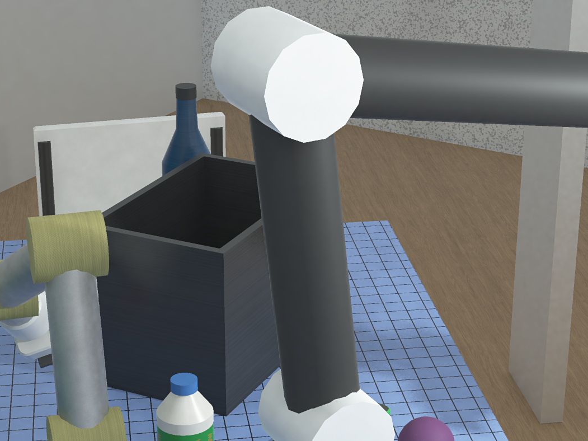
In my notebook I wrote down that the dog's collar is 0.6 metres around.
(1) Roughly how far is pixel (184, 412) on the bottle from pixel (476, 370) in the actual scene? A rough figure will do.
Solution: Around 2.4 metres.
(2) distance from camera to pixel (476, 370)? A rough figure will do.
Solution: It's about 3.9 metres away.
